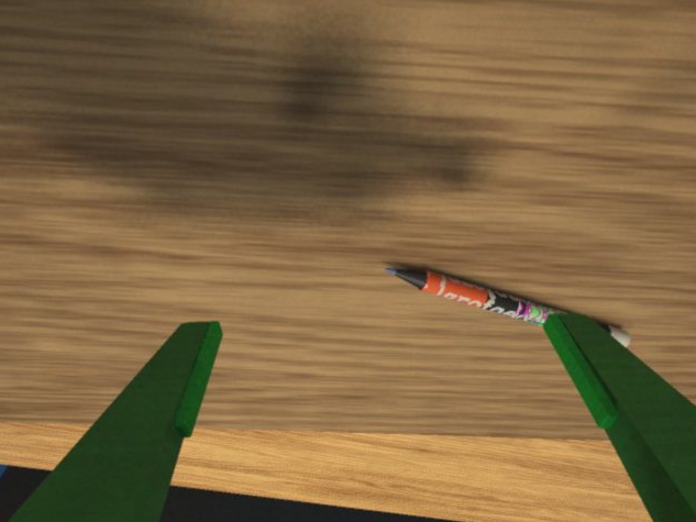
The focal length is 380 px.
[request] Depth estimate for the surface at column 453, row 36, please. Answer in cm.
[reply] 11.8
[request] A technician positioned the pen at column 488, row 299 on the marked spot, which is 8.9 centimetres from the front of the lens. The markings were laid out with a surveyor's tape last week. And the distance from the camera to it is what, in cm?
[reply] 8.9
